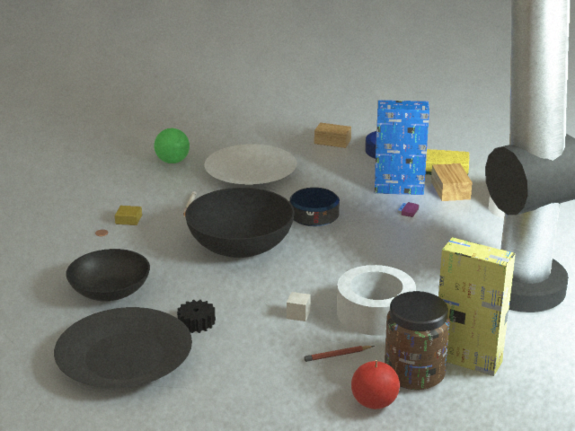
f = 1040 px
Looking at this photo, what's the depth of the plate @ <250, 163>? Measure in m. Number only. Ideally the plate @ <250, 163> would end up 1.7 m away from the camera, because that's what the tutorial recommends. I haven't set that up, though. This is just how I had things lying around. 1.95
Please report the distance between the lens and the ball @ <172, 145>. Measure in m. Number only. 1.92
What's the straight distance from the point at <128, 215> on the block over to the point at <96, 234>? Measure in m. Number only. 0.06
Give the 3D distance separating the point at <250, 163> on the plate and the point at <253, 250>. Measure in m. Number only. 0.37
